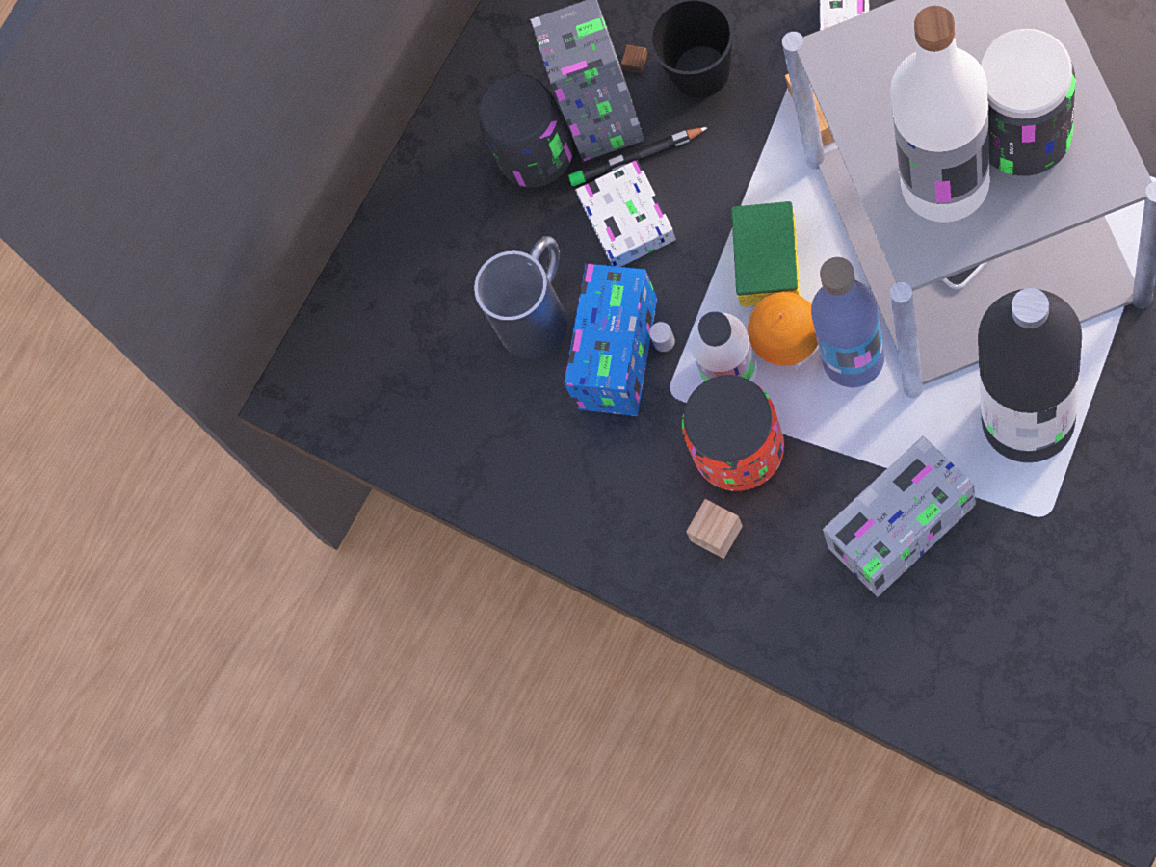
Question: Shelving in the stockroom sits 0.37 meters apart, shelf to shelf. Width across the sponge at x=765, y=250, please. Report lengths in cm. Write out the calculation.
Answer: Distance from the camera ≈ 235.8 cm
Opposite edges: (734, 256), (797, 252)
Apparent size = sqrt((797 - 734)^2 + (256 - 252)^2) = 63 px
Focal length ≈ 2440 px
Real size = distance from the camera * apparent size / focal length = 235.8 * 63 / 2440 = 6.1 cm
